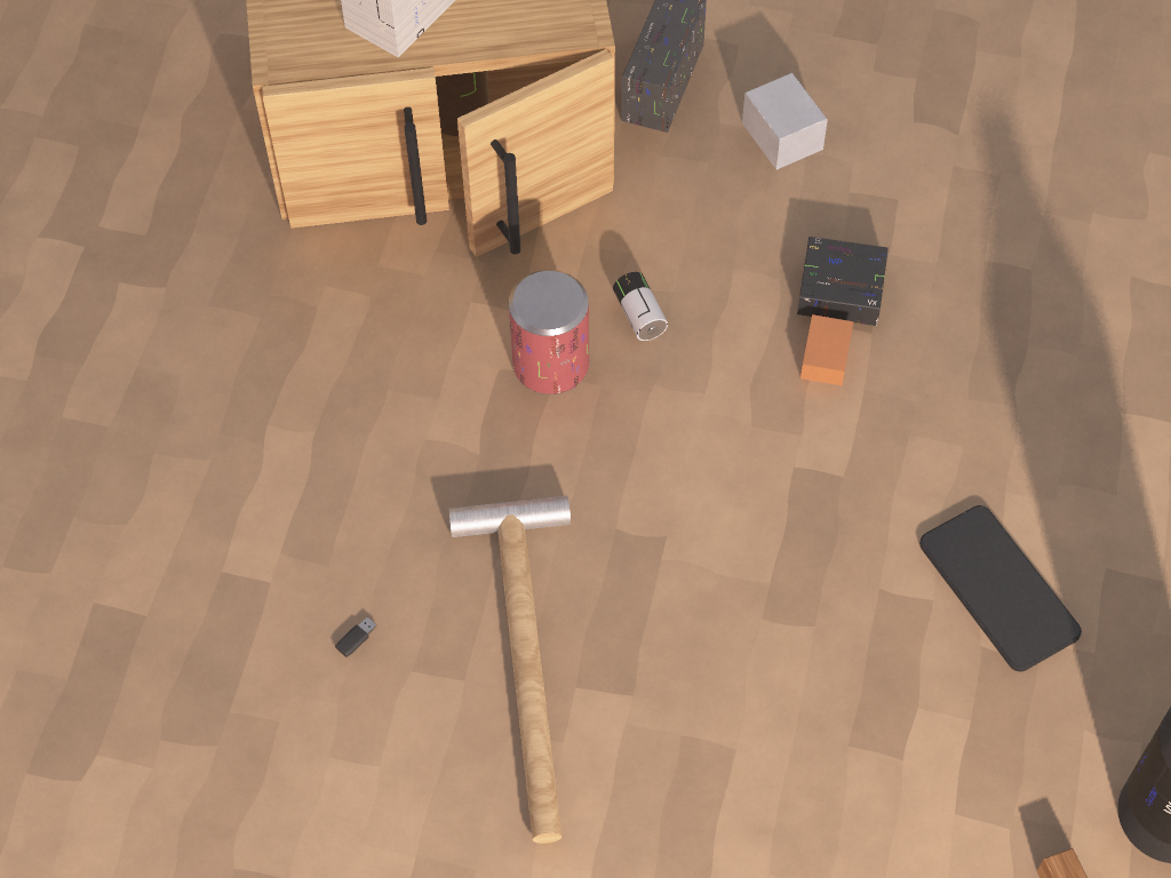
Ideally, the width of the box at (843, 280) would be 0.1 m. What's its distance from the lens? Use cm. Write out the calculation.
Physical size ~ 7.7 cm
Edge pixels: (803, 275), (881, 286)
Size in pixels = sqrt((881 - 803)**2 + (286 - 275)**2) = 79 px
Focal length ~ 2070 px
Depth = focal length * physical size / size in pixels = 2070 * 7.7 / 79 = 201.8 cm
